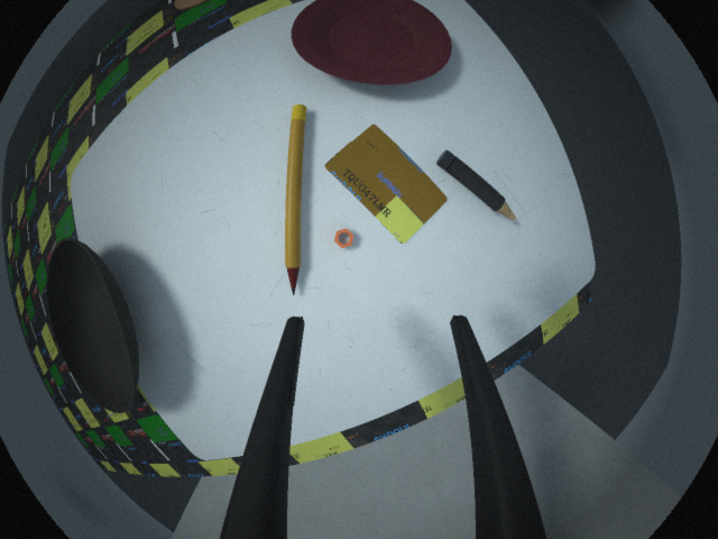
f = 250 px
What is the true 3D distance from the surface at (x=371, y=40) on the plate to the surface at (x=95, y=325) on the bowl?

43.4 cm

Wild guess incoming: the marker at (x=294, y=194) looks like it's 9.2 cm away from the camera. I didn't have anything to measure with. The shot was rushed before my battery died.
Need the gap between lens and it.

16.5 cm

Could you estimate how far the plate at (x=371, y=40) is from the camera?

15.6 cm

